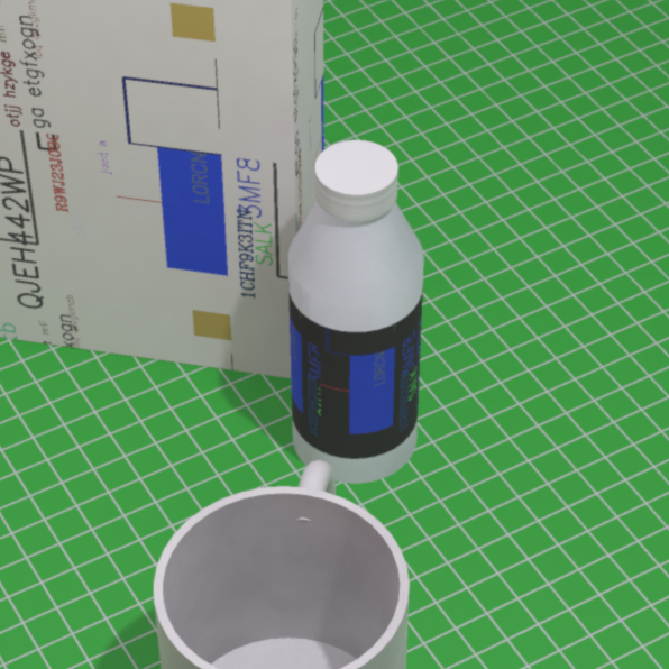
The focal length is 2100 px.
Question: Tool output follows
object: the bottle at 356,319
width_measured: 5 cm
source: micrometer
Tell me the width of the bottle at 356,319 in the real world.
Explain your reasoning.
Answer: Actual span ≈ 5.0 cm, as given
There's nothing to calculate: the width is 5.0 cm.
